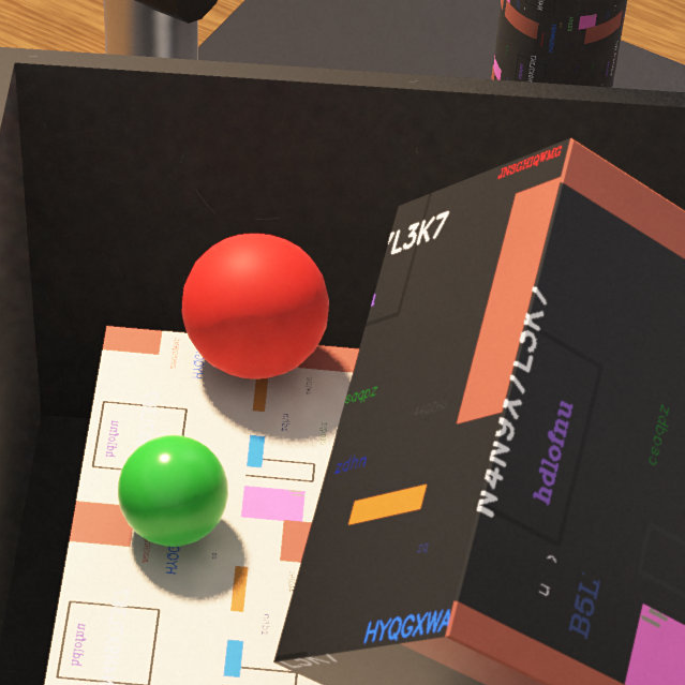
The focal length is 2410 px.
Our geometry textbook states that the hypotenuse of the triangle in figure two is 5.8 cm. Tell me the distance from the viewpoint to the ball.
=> about 90.6 cm
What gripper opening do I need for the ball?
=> about 4.2 cm
